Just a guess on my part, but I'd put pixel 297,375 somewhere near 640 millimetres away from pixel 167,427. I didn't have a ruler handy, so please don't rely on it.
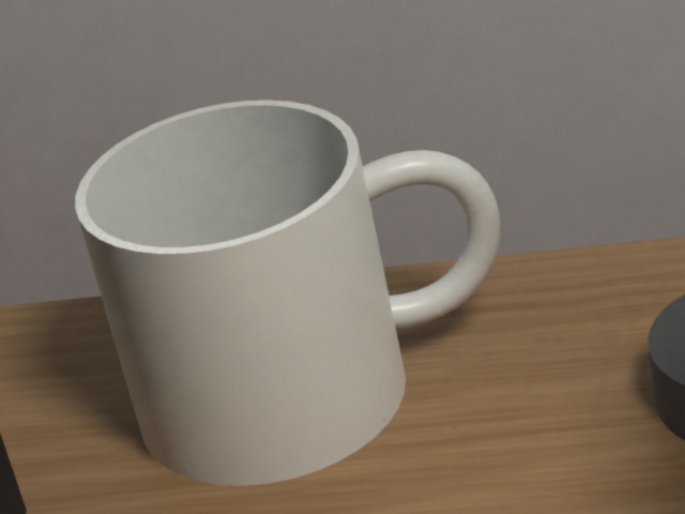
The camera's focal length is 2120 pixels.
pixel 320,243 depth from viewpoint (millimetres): 579
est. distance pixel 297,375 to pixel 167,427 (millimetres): 45
